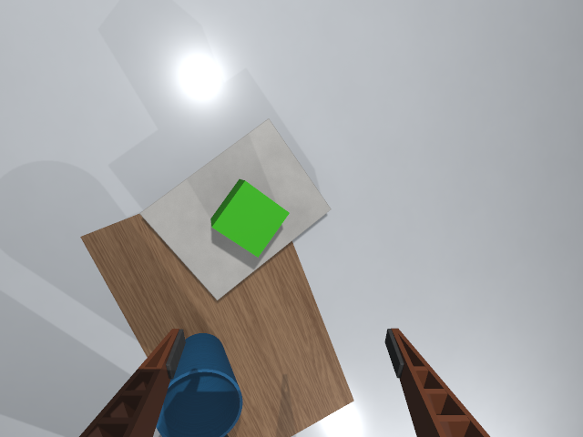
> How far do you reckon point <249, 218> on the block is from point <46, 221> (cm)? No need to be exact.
23cm
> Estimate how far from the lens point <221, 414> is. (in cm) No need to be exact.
36cm
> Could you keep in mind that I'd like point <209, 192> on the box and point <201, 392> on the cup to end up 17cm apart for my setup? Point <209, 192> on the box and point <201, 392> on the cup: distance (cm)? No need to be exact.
25cm
